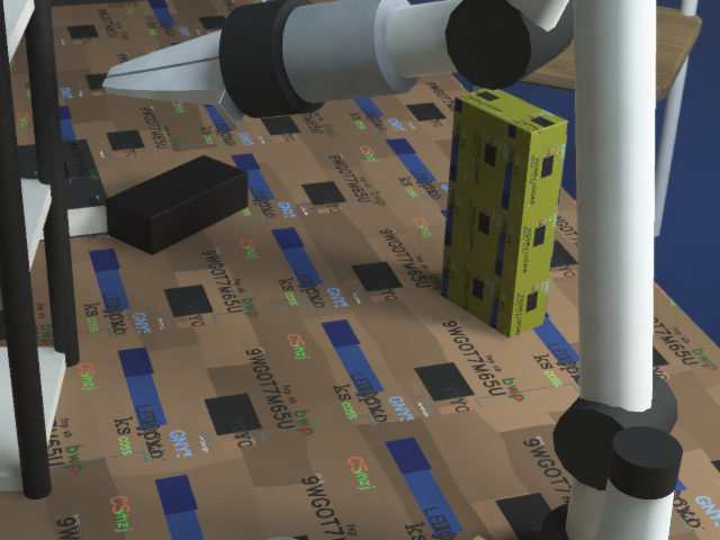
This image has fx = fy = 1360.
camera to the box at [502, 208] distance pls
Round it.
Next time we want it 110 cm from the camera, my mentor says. 105 cm
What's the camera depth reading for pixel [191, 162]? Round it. 127 cm
